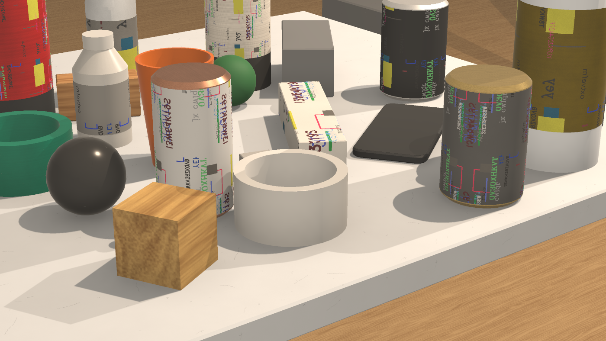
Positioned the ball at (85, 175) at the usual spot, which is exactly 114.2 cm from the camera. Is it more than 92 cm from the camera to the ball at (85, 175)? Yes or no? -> Yes.
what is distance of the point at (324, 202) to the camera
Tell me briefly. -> The depth is 111.2 cm.
